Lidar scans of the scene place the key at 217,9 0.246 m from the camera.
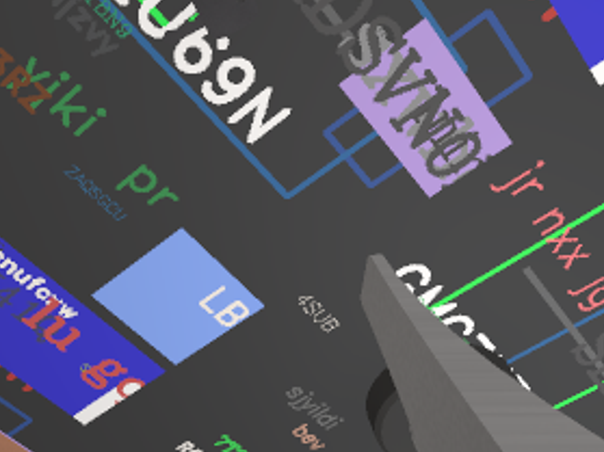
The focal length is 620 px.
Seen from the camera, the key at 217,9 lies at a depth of 0.246 m.
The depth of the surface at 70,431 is 0.365 m.
